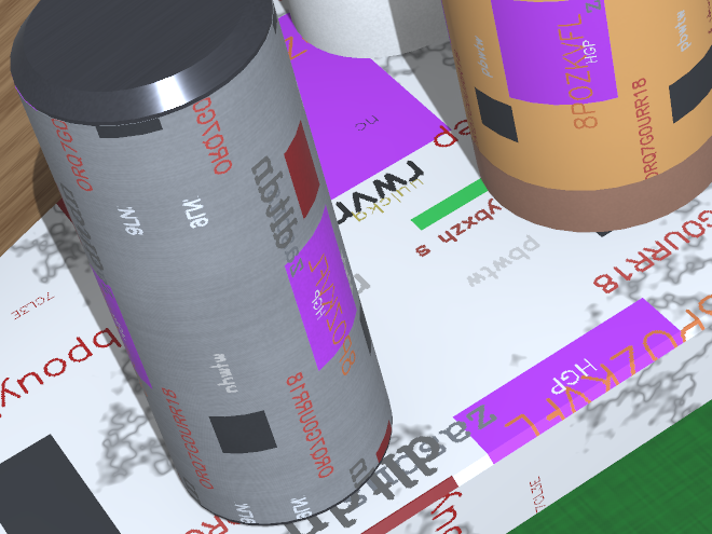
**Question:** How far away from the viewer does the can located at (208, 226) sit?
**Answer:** 394 mm

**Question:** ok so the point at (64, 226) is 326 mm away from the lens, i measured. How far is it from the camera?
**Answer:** 326 mm

